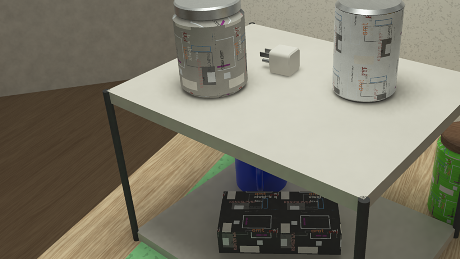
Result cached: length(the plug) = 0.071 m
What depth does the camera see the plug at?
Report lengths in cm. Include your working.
Physical span ≈ 7.1 cm (from the question)
Edges: (260, 55), (299, 63)
Span in pixels = √((299 - 260)² + (63 - 55)²) = 40 px
Focal length ≈ 530 px
Distance = focal length × physical span / span in pixels = 530 × 7.1 / 40 = 94.1 cm
